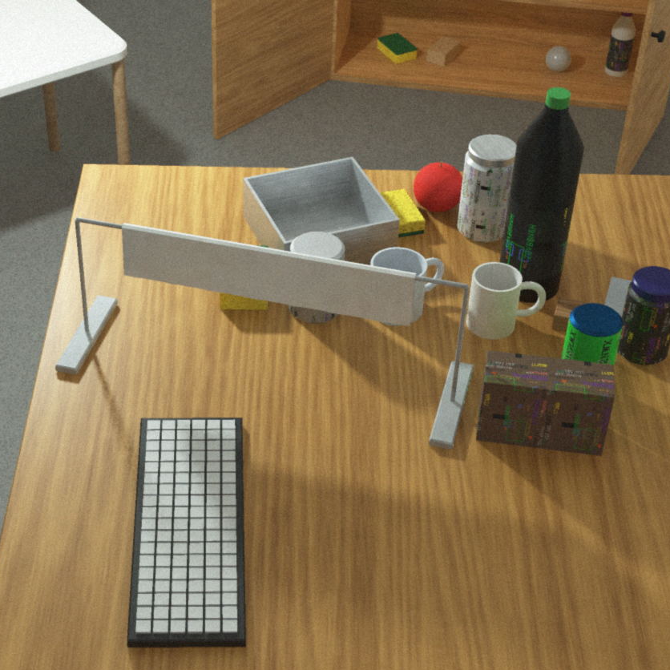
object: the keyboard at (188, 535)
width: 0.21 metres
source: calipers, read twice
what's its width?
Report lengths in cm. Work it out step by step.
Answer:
Physical size ≈ 21.0 cm (your figure)
So the width is 21.0 cm.
